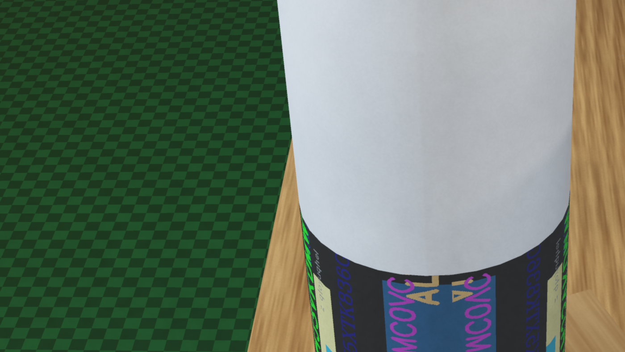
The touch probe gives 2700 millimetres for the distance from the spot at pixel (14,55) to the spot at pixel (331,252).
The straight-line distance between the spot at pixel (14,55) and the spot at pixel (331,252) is 2700 millimetres.
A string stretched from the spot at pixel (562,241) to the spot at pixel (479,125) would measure 90 millimetres.
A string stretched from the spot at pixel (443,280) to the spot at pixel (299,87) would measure 93 millimetres.
